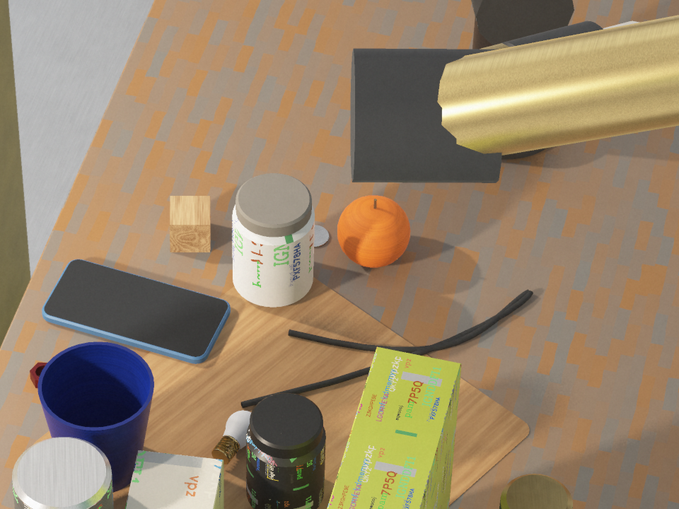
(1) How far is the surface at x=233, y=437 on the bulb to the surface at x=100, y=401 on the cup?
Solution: 0.11 m
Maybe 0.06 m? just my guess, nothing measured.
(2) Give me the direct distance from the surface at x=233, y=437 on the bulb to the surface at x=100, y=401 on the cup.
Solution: 0.11 m
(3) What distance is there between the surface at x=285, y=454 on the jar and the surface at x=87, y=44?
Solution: 1.6 m
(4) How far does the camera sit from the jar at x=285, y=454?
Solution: 2.14 m
